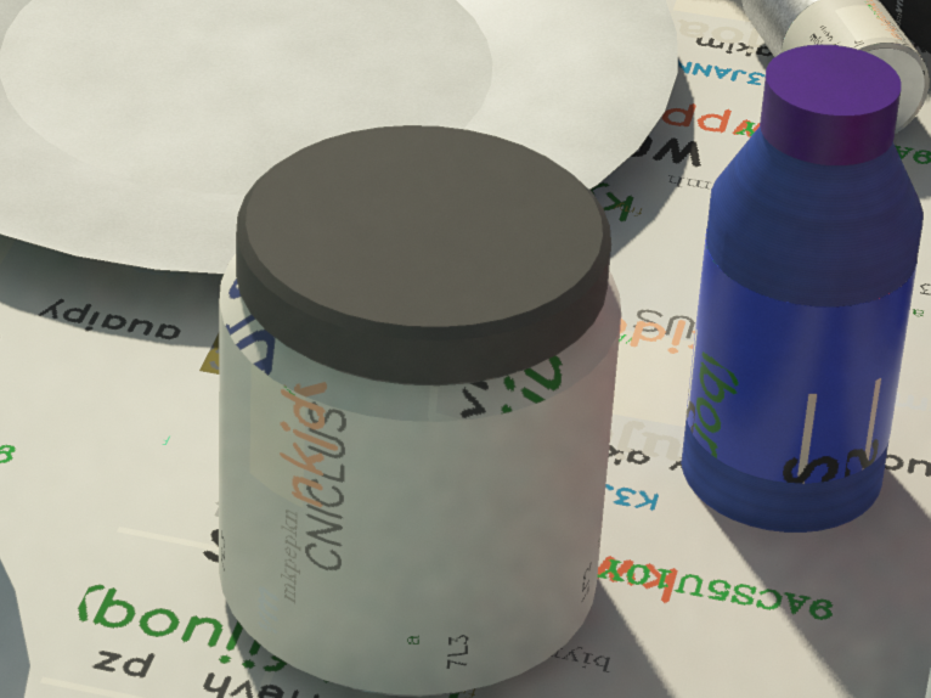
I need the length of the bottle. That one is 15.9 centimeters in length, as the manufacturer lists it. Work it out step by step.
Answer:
Physical size ≈ 15.9 cm (given)
There's nothing to calculate: the length is 15.9 cm.
